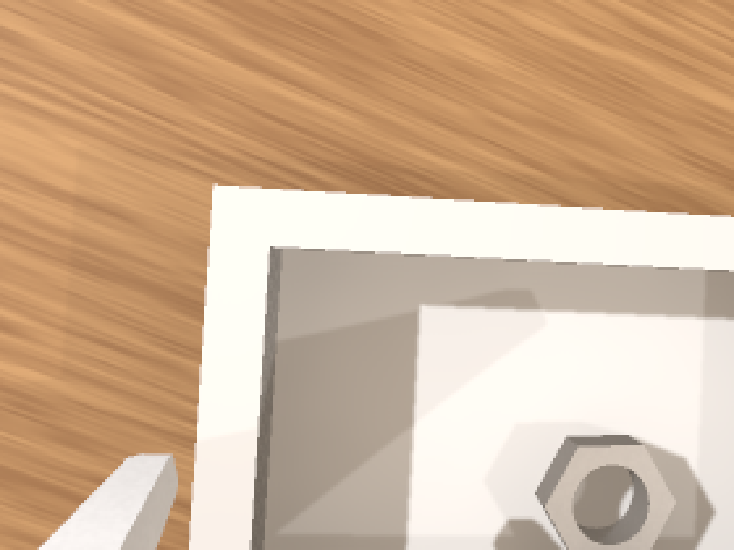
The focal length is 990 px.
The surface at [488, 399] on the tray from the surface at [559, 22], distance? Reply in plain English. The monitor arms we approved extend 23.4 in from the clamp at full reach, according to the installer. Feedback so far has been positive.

Taking depth into account, the surface at [488, 399] on the tray and the surface at [559, 22] are 2.2 in apart.

